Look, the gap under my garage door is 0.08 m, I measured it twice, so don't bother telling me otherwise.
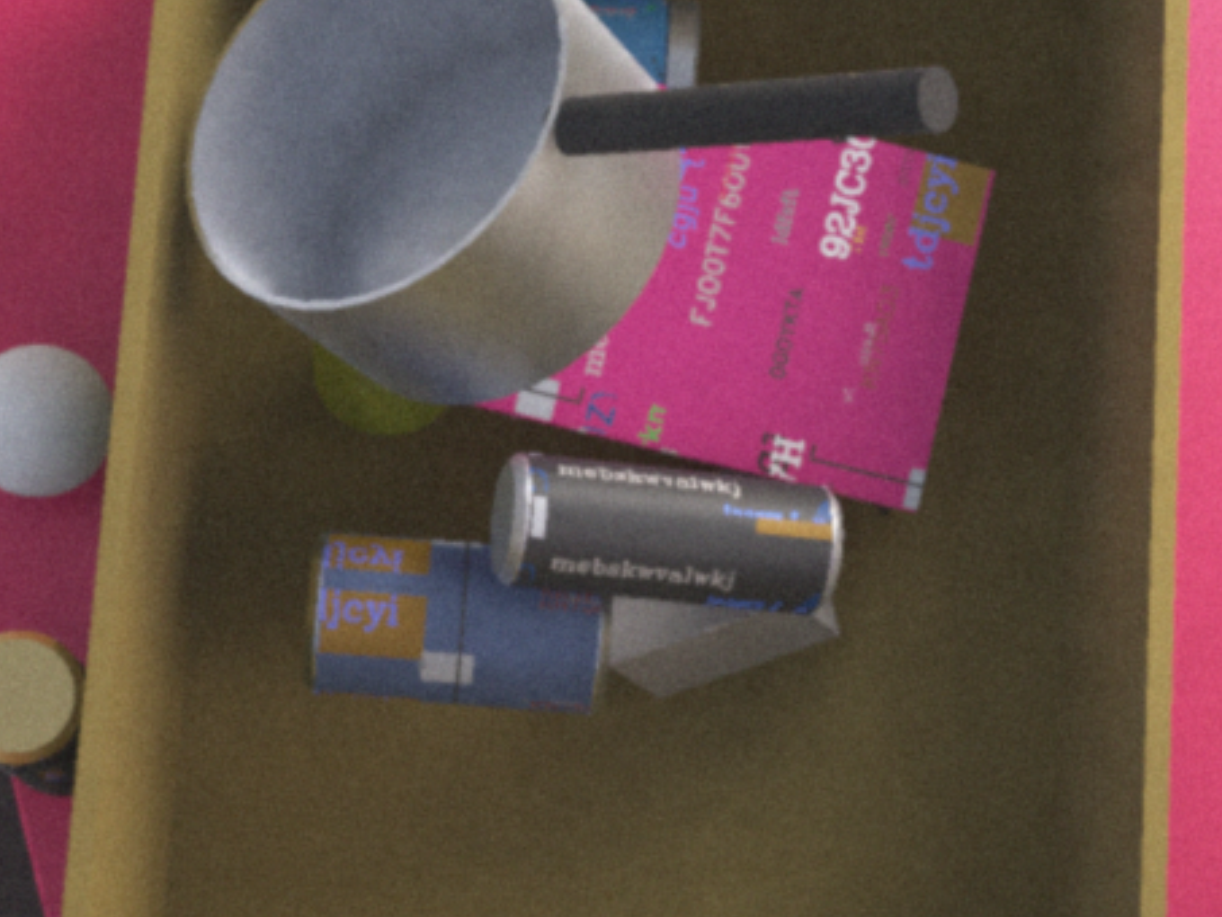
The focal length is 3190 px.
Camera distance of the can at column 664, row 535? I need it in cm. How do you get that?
Physical span ≈ 5.2 cm
Edges: (659, 600), (673, 469)
Span in pixels = √((673 - 659)² + (600 - 469)²) = 132 px
Distance from the camera = focal length · physical span / span in pixels = 3190 · 5.2 / 132 = 125.7 cm
